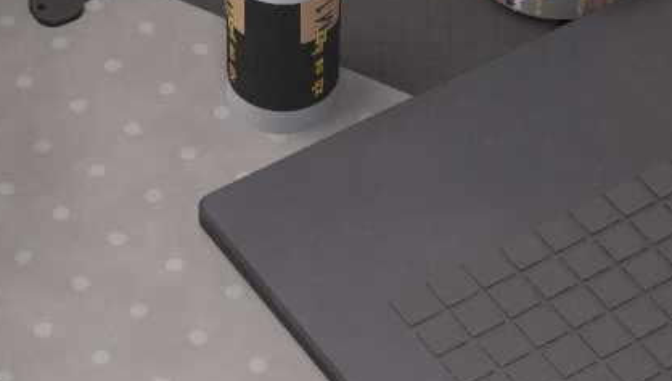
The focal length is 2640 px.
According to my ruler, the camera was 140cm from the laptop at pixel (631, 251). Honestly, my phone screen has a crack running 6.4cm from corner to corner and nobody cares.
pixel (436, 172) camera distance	143.7cm
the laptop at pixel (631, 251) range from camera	140cm
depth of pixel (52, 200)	143.9cm
